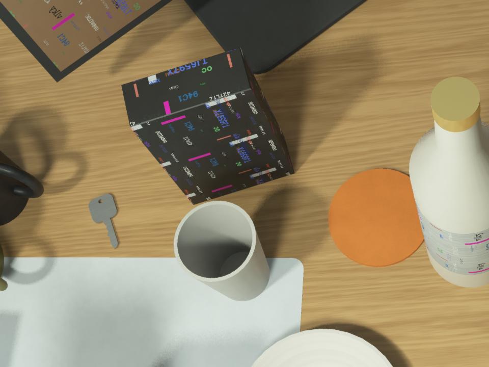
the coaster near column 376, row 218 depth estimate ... 95 centimeters
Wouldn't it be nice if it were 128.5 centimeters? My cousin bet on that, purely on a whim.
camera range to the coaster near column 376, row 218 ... 95 centimeters
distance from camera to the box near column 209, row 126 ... 85.3 centimeters
